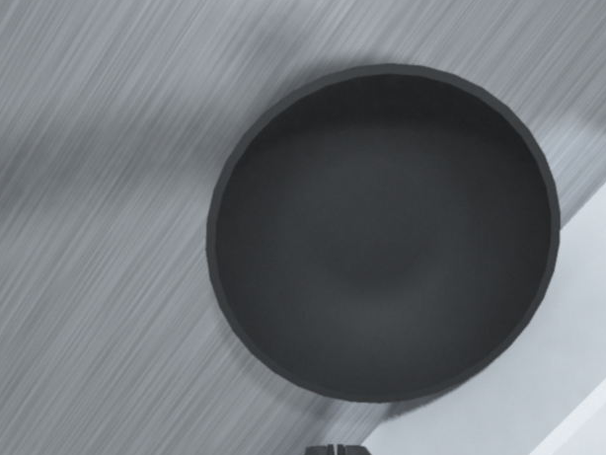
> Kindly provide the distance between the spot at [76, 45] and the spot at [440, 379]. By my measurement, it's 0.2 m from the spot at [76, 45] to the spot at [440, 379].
0.2 m
